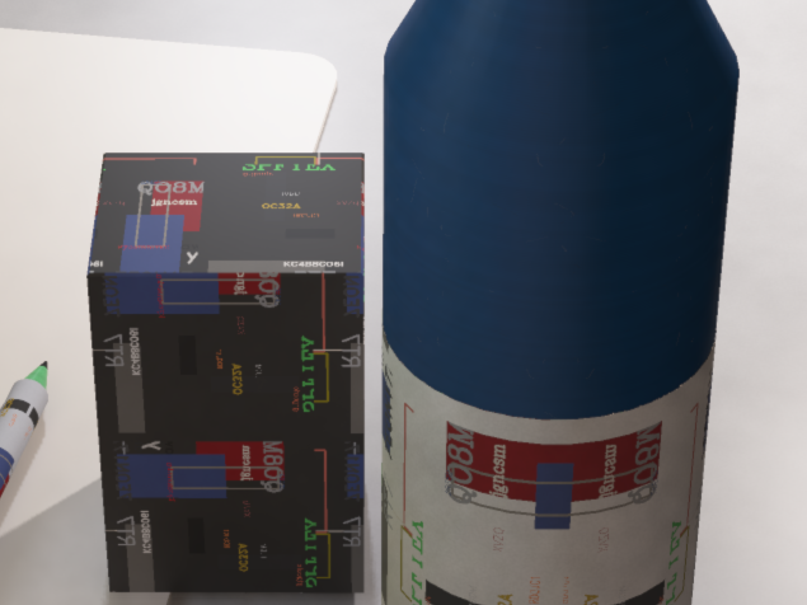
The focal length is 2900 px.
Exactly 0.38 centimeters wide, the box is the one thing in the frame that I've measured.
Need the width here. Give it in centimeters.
Roughly 8 centimeters. The 0.38 centimeters figure must have the wrong number or unit.
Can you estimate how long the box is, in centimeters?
13.7 centimeters
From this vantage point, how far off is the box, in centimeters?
85.4 centimeters
